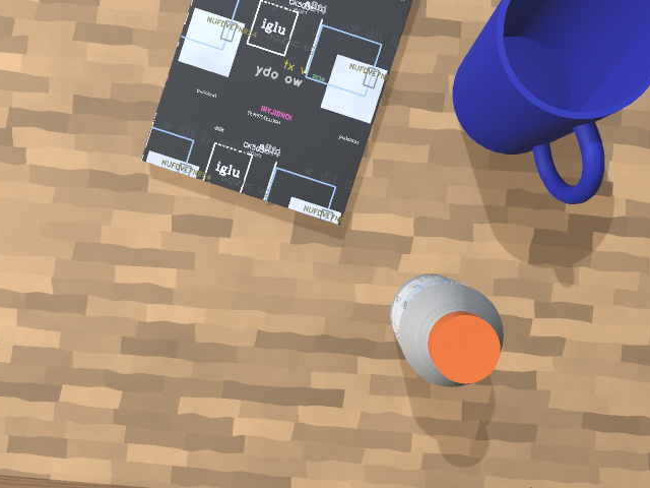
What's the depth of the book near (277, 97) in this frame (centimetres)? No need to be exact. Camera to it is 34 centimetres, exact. 34 centimetres
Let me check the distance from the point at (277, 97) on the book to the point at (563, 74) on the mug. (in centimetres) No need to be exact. Approximately 18 centimetres
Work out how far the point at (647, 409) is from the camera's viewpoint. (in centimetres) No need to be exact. Approximately 35 centimetres
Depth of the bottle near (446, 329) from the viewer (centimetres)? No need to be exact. Approximately 24 centimetres
